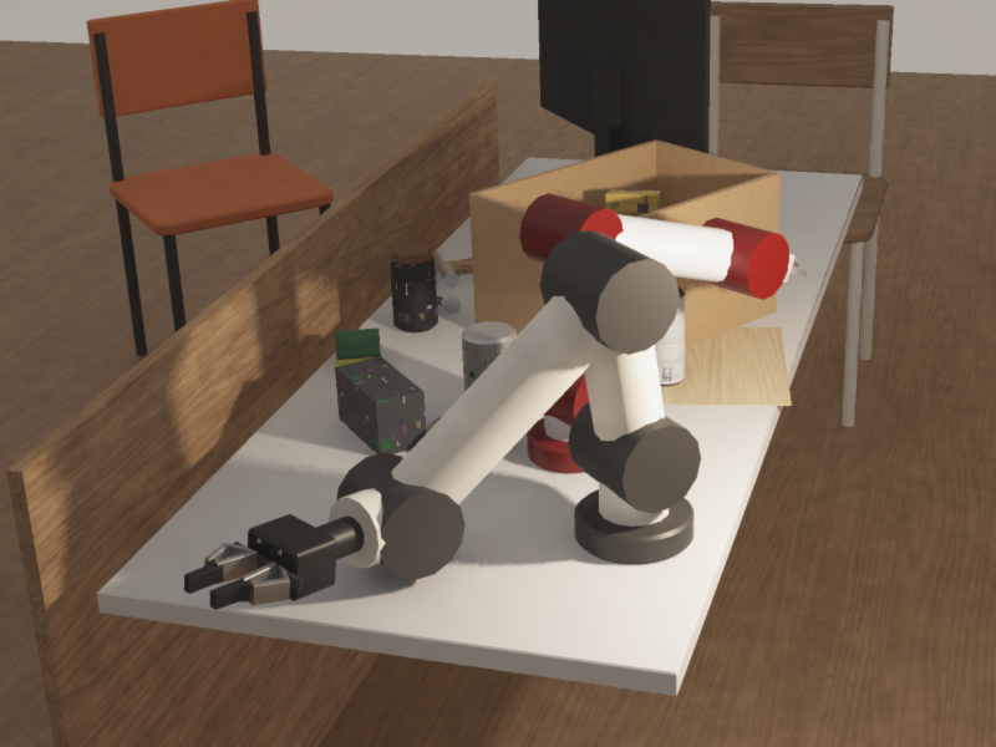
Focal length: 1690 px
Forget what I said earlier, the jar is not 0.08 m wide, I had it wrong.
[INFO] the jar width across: 0.07 m.
